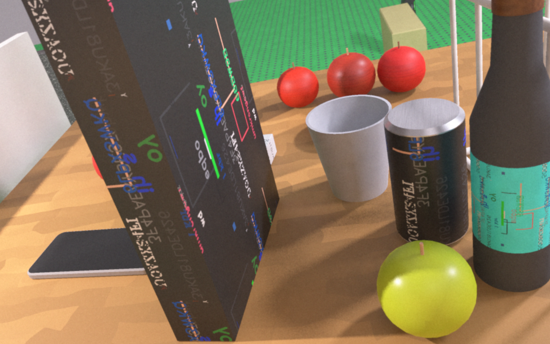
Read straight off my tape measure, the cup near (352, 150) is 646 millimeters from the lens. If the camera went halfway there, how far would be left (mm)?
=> 323 millimeters
